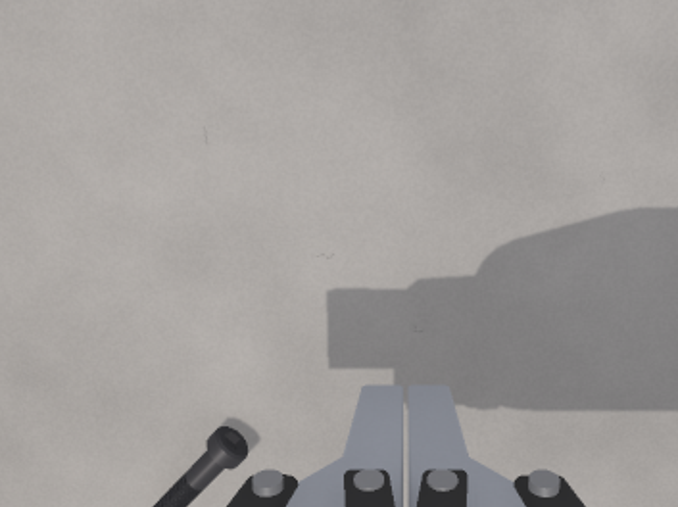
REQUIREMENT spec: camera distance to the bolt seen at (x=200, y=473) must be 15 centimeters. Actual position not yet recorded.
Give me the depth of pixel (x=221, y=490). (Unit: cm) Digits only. 18.8
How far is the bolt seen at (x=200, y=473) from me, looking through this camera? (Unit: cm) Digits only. 17.8
